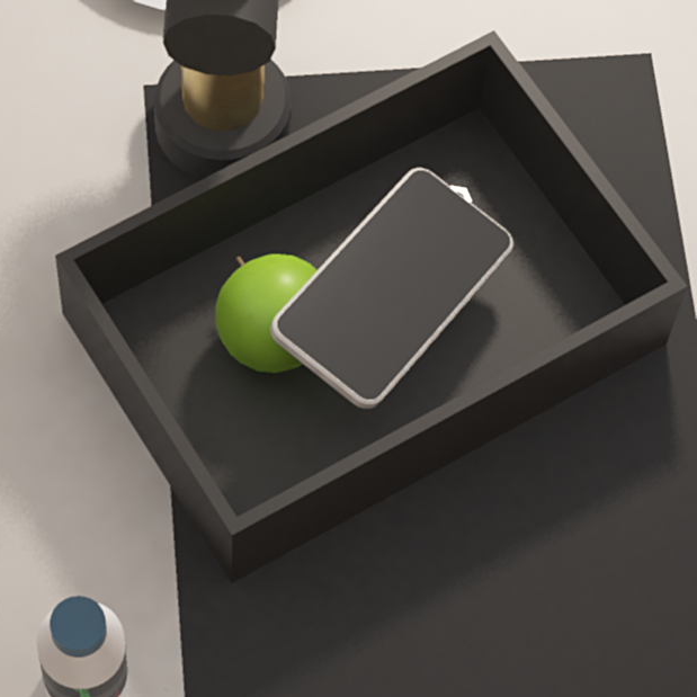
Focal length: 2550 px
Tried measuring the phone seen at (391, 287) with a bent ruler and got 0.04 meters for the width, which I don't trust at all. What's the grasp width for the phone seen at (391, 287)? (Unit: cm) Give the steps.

Distance ≈ 146.4 cm
Edges: (342, 244), (442, 330)
Span in pixels = √((442 − 342)² + (330 − 244)²) = 132 px
Physical span = distance × span in pixels ÷ focal length = 146.4 × 132 ÷ 2550 = 7.6 cm
